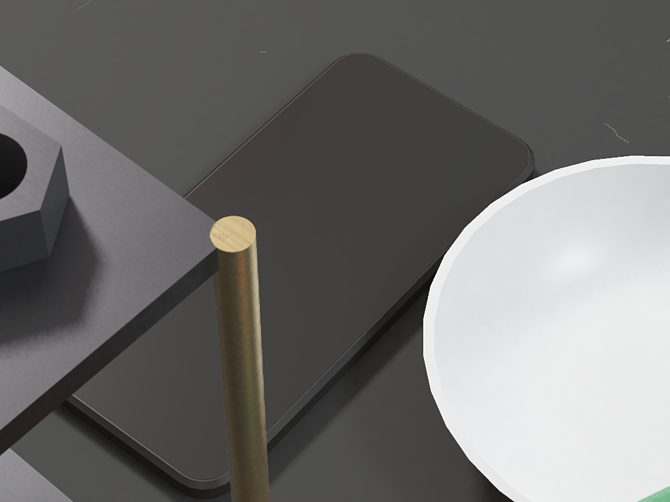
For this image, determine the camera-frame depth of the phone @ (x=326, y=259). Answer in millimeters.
around 543 millimetres
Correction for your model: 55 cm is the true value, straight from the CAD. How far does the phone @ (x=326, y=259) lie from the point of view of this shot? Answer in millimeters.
550 millimetres
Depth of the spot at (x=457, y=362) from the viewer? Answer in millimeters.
around 515 millimetres
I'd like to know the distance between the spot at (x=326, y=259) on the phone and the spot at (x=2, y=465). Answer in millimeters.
around 111 millimetres
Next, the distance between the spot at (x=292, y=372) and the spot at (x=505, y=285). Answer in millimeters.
around 66 millimetres
